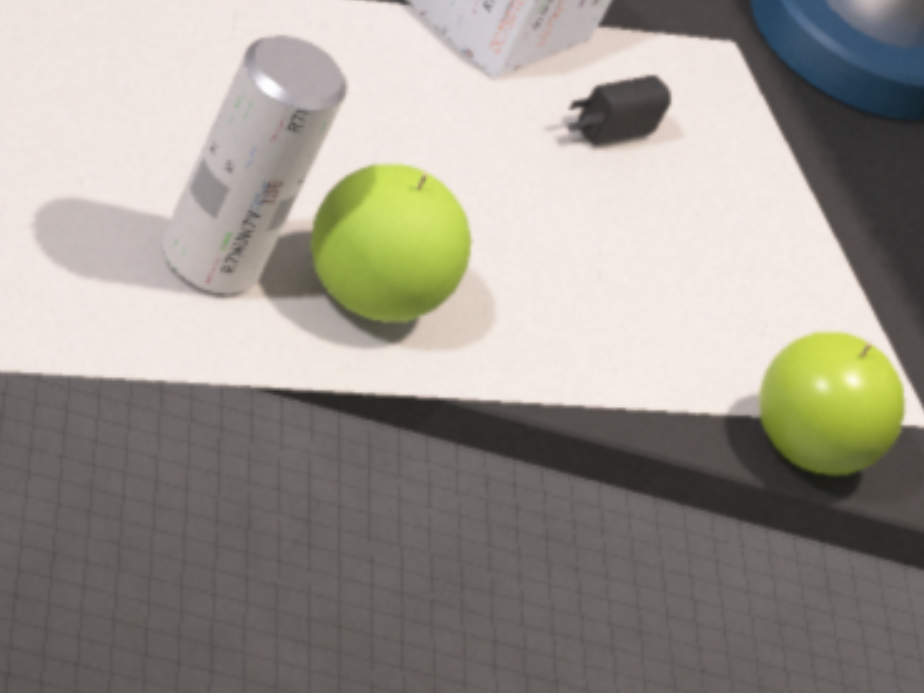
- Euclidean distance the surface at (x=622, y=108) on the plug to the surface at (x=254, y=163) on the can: 32 centimeters.
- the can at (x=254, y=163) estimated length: 14 centimeters.
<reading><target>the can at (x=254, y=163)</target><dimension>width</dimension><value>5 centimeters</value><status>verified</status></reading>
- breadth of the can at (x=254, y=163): 5 centimeters.
